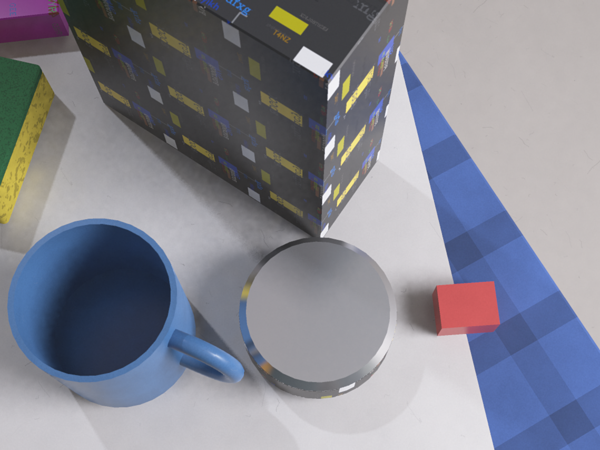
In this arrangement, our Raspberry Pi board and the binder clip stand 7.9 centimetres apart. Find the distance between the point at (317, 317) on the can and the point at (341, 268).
3 centimetres
